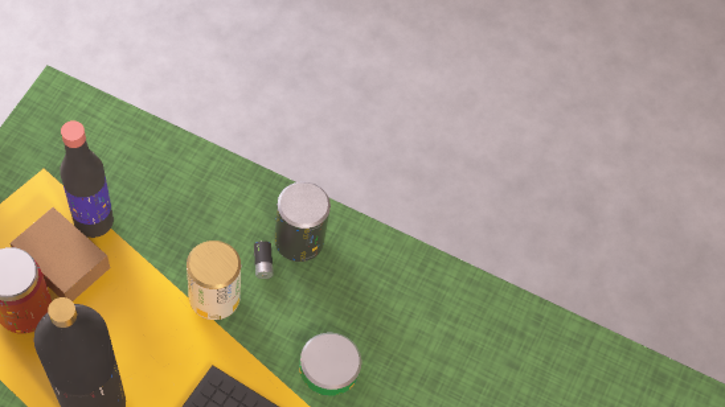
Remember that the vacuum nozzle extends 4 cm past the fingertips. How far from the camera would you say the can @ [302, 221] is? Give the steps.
Real size ≈ 7.0 cm
Edge pixels: (277, 219), (327, 224)
Size in pixels = √((327 - 277)² + (224 - 219)²) = 50 px
Focal length ≈ 1030 px
Depth = focal length × real size / size in pixels = 1030 × 7.0 / 50 = 144.2 cm
